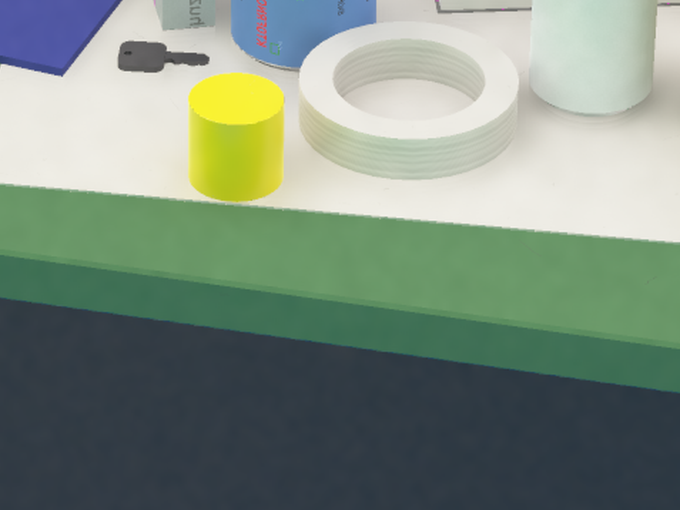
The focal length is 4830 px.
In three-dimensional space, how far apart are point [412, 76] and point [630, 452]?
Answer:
0.9 m
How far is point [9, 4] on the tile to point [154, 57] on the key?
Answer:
0.1 m
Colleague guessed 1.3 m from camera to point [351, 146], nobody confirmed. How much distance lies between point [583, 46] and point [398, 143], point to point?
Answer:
0.1 m
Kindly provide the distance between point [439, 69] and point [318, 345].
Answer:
0.9 m
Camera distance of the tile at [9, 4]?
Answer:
2.5 m
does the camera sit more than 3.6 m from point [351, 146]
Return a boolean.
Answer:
false
